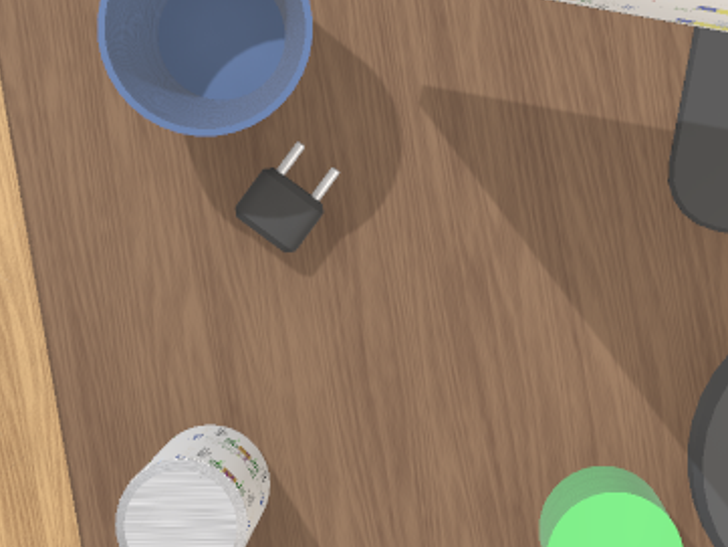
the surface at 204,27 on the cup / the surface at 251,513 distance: 0.23 meters
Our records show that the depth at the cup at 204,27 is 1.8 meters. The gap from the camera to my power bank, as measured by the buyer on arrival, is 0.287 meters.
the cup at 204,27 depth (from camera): 1.8 meters
